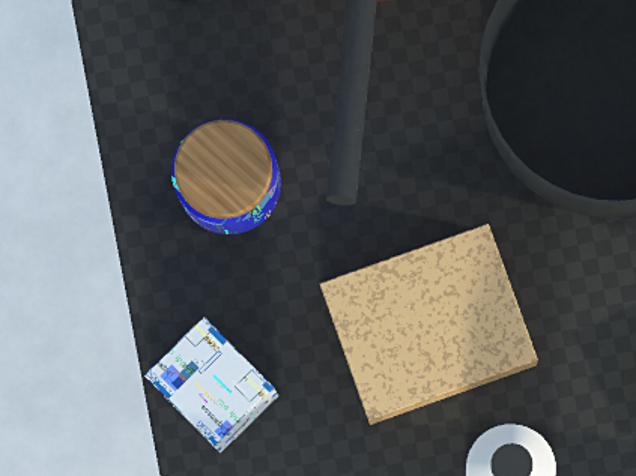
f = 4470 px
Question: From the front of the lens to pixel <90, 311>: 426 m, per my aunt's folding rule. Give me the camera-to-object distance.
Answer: 426 m can't be right. It looks like about 426 cm.

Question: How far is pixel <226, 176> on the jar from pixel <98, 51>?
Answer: I get 18 cm.

